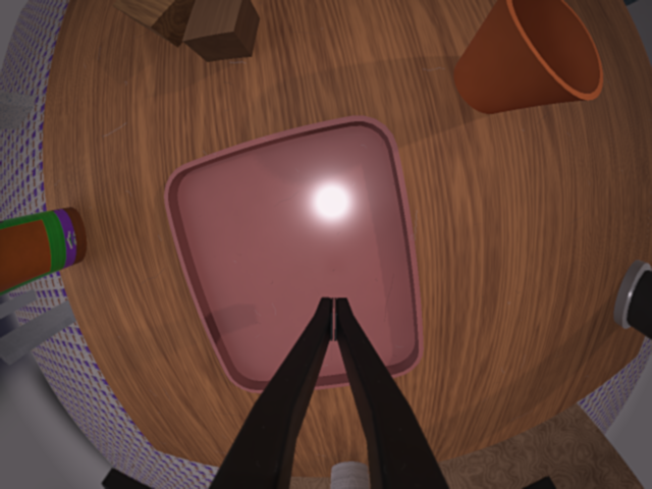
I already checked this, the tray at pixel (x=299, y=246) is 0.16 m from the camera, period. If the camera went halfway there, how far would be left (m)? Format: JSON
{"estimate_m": 0.08}
